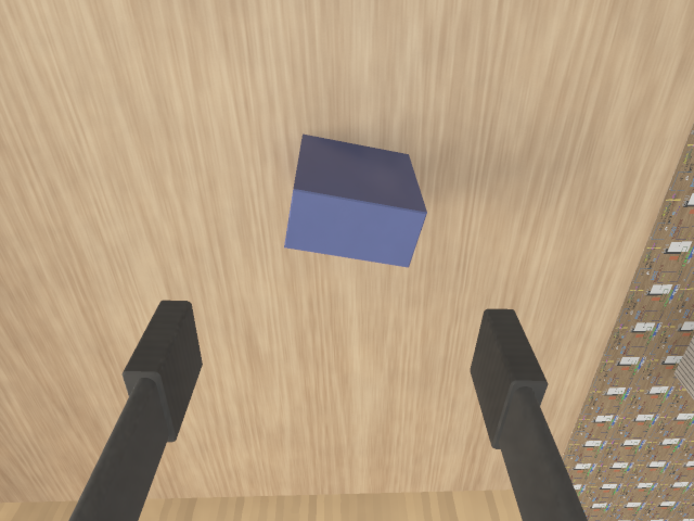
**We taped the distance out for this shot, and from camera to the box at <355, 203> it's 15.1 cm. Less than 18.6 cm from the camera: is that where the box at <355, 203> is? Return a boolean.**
True

